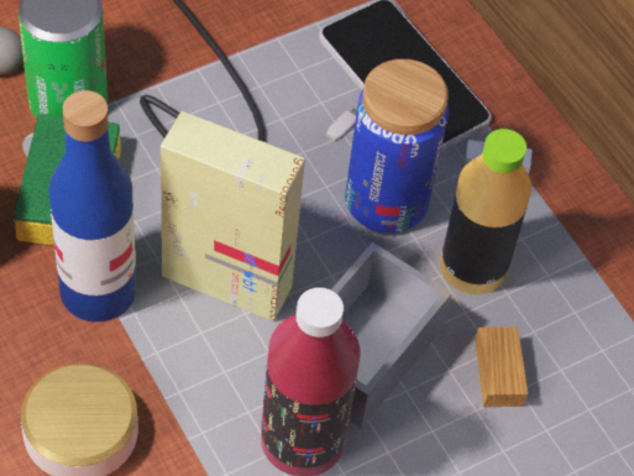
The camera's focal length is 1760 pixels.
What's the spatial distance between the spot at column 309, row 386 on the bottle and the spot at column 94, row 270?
209 mm
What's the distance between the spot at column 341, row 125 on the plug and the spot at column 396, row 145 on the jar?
~161 mm
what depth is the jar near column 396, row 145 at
It's about 1322 mm away.
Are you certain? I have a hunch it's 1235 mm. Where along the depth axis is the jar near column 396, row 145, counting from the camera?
Its depth is about 1322 mm.
